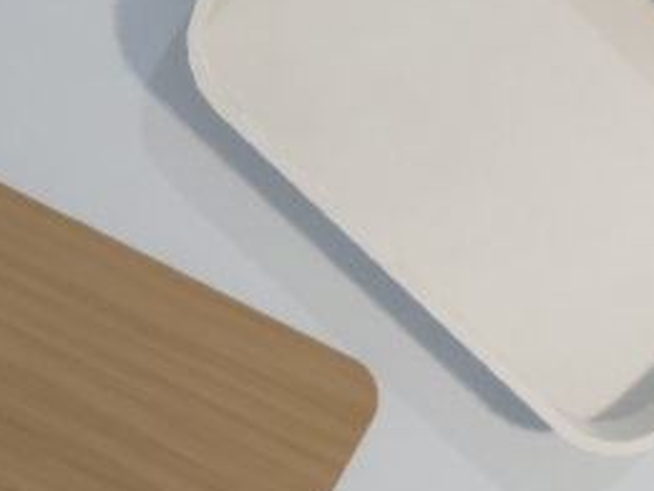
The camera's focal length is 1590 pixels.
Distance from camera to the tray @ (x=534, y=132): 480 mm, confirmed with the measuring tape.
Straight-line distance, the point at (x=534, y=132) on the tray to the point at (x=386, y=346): 80 mm.
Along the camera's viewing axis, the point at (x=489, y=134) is 479 mm out.
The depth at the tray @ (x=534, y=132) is 480 mm.
